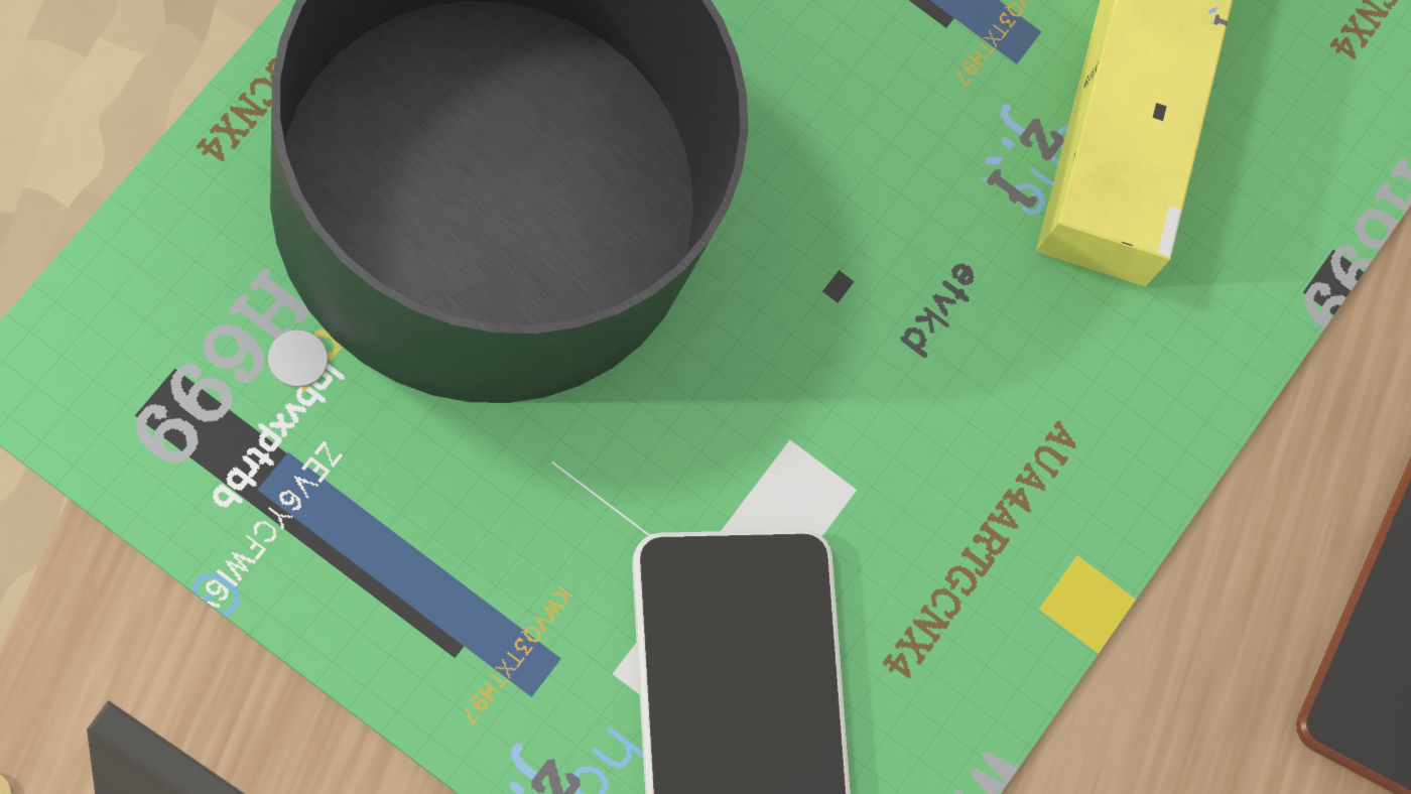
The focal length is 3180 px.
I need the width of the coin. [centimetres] 2.2 centimetres
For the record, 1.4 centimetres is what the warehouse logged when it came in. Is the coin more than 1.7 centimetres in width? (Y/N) N
